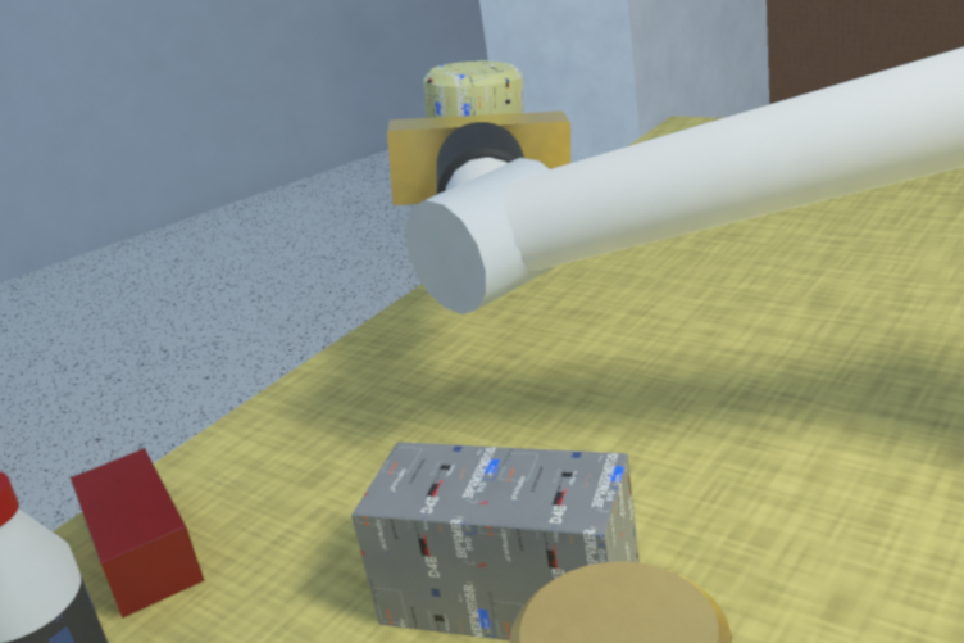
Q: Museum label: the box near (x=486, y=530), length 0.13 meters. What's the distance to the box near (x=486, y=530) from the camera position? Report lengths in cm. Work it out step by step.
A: True span ~ 13.0 cm (your figure)
Opposite edges: (357, 536), (637, 550)
Apparent span = sqrt((637 - 357)**2 + (550 - 536)**2) = 280 px
Focal length ~ 1000 px
Distance = focal length * true span / apparent span = 1000 * 13.0 / 280 = 46.4 cm
